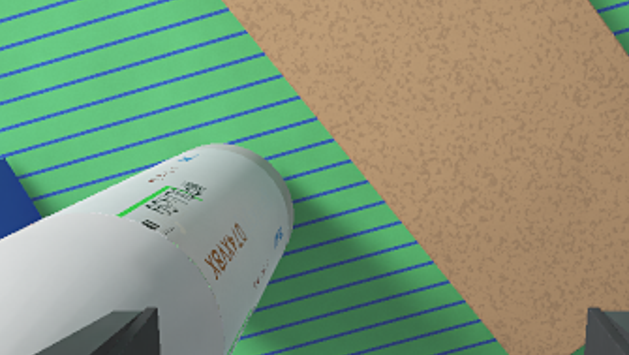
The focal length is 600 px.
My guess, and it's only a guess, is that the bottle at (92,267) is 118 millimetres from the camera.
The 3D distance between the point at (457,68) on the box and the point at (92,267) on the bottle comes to 144 millimetres.
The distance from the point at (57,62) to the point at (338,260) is 145 millimetres.
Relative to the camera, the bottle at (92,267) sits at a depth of 124 millimetres.
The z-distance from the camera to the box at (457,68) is 214 millimetres.
